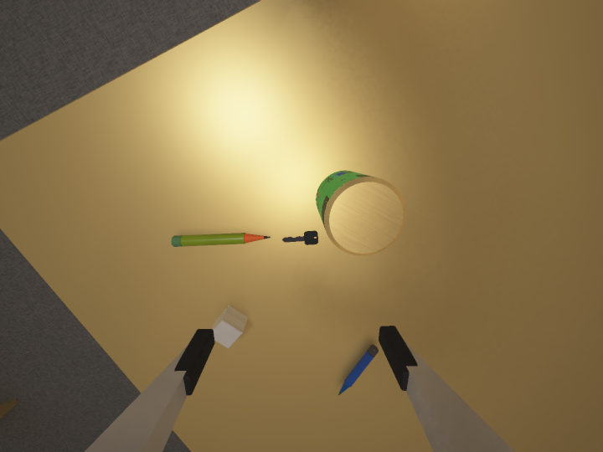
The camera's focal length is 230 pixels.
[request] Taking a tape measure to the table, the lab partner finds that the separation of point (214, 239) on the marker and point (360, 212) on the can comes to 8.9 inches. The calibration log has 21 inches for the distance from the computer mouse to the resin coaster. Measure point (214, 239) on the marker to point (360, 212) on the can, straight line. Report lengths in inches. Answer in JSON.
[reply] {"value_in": 8.9}
